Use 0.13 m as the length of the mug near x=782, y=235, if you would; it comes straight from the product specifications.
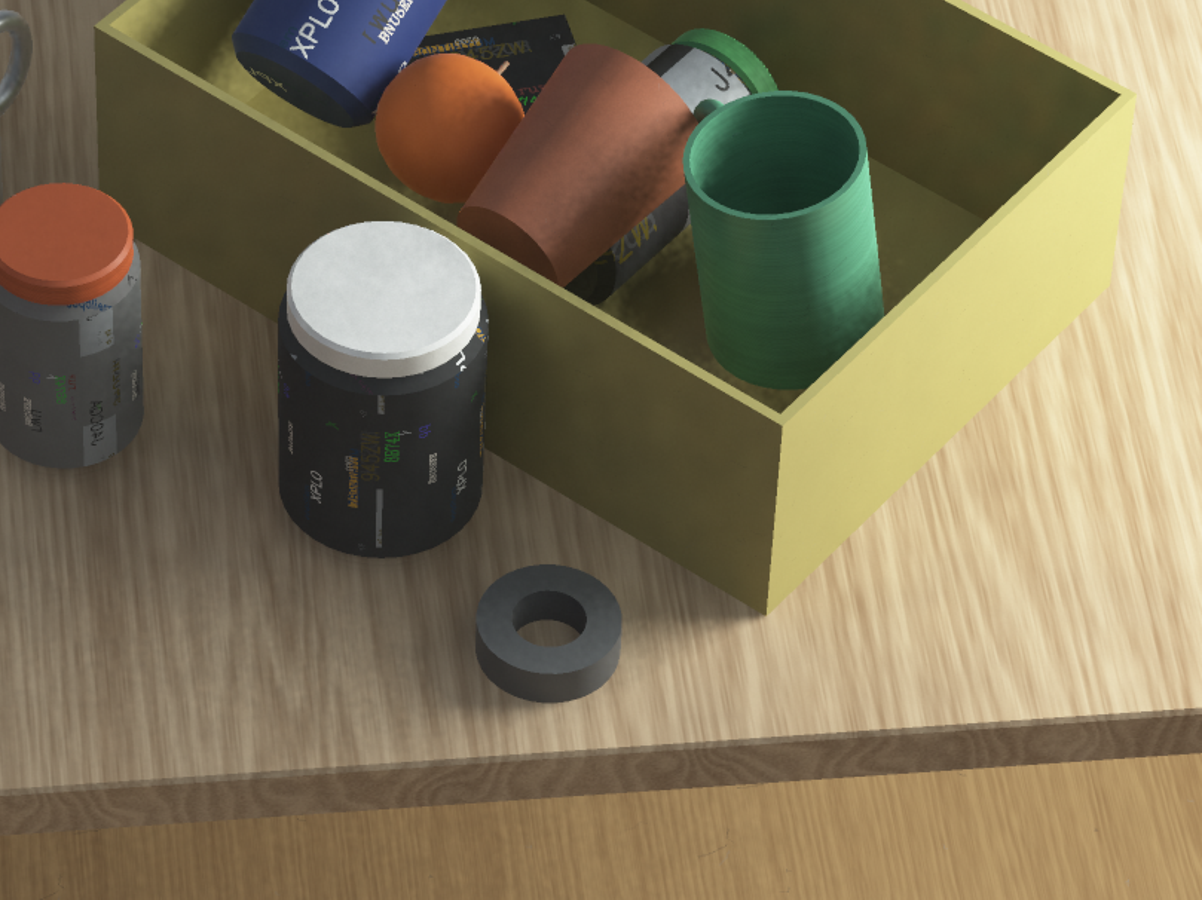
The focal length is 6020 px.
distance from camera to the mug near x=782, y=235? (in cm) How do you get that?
True size ≈ 13.0 cm (as stated)
Edges: (767, 93), (800, 388)
Size in pixels = √((800 − 767)² + (388 − 93)²) = 297 px
Depth = focal length × true size ÷ size in pixels = 6020 × 13.0 ÷ 297 = 263.5 cm
